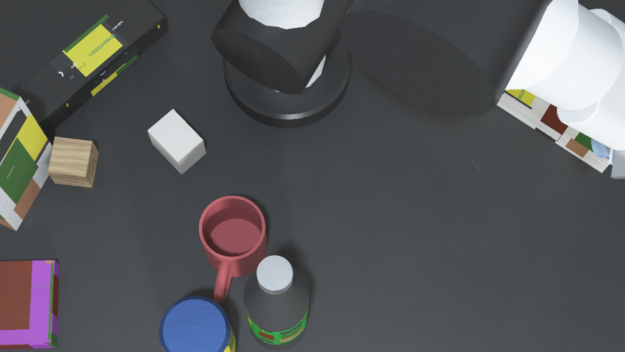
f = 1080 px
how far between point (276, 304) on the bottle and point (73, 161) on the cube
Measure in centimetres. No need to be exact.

31

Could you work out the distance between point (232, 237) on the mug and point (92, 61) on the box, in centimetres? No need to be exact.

24

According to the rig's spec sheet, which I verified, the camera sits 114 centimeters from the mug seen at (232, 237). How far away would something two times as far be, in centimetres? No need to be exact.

228

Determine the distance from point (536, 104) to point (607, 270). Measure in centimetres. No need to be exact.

19

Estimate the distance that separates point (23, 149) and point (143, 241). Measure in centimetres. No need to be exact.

16

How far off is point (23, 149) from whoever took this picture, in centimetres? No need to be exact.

106

